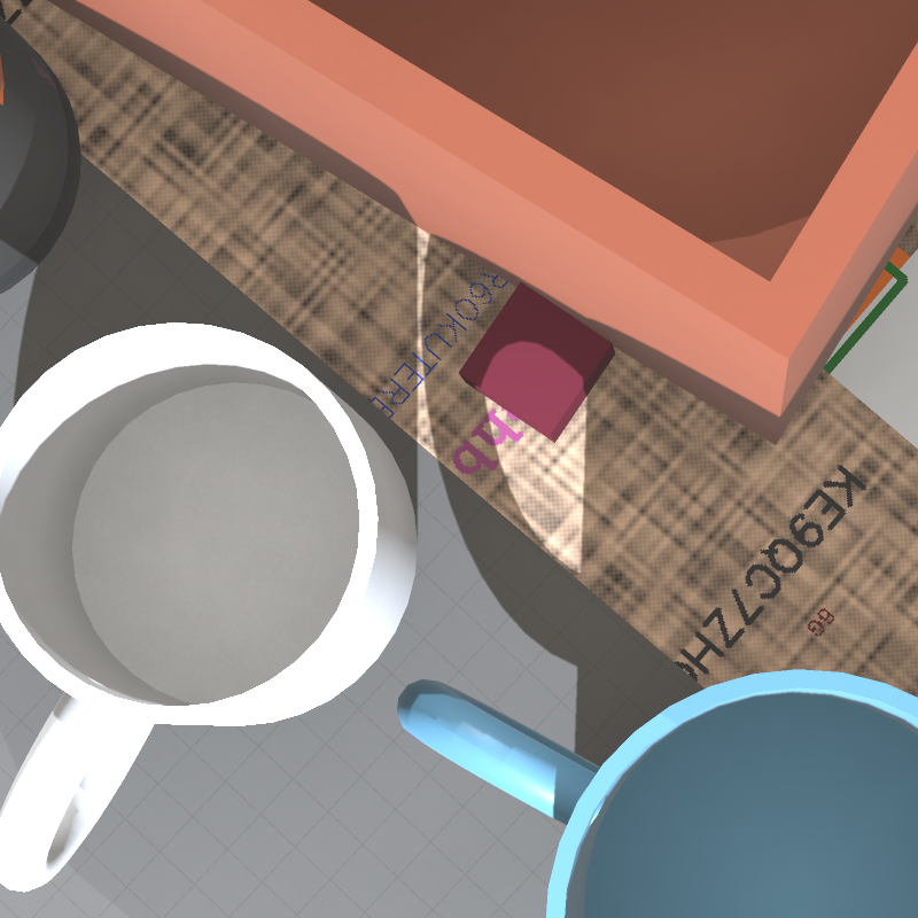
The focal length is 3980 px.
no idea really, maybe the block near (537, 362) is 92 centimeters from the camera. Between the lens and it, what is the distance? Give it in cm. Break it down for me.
Actual span ≈ 2.1 cm
Edge pixels: (489, 329), (587, 395)
Span in pixels = sqrt((587 - 489)^2 + (395 - 329)^2) = 118 px
Distance = focal length * actual span / span in pixels = 3980 * 2.1 / 118 = 70.8 cm
